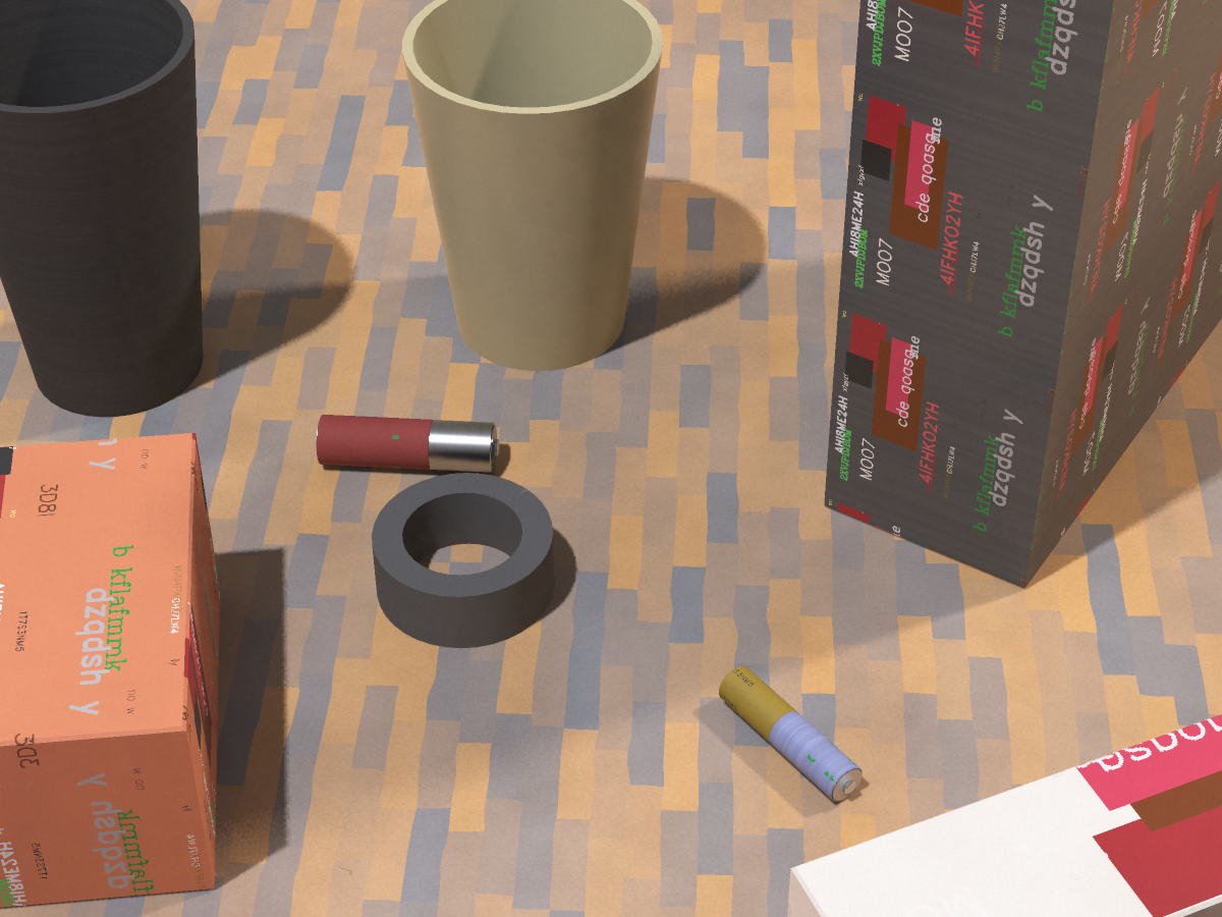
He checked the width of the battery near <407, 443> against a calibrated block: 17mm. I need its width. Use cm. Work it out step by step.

True size = 1.7 cm (as stated)
No estimate is needed, so the answer is 1.7 cm.
